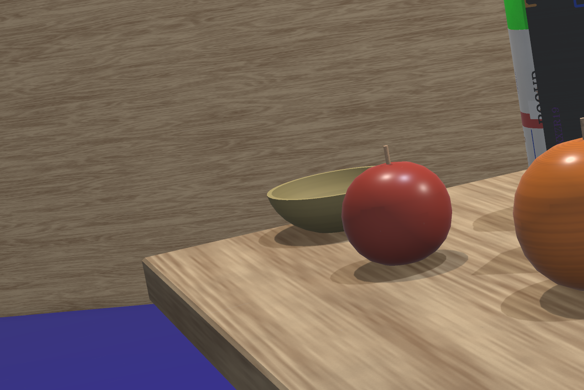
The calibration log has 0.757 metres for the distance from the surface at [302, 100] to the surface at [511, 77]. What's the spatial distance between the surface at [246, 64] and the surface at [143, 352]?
1.104 metres.
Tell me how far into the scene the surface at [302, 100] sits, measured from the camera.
5.569 metres.
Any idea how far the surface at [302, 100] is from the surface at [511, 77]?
0.757 metres.
